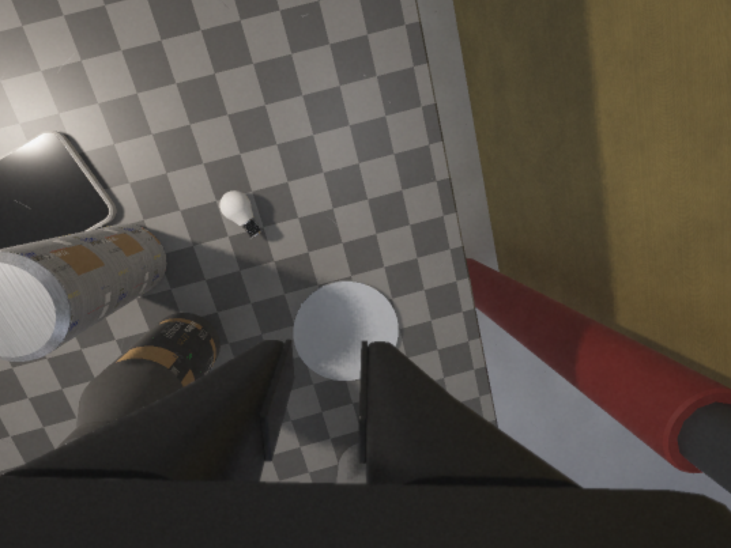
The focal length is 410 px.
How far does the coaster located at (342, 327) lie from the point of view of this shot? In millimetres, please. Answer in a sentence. The distance from the camera to the coaster located at (342, 327) is 339 millimeters.
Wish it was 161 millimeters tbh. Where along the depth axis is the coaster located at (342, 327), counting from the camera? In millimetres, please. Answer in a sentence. The range from the camera to the coaster located at (342, 327) is 339 millimeters.
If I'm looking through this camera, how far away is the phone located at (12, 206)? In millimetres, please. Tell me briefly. The phone located at (12, 206) sits 289 millimeters from the camera.
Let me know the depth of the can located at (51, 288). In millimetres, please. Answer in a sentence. The distance from the camera to the can located at (51, 288) is 185 millimeters.
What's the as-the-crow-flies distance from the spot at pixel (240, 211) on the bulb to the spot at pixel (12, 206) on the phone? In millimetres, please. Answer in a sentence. A straight line from the spot at pixel (240, 211) on the bulb to the spot at pixel (12, 206) on the phone would be 159 millimeters long.
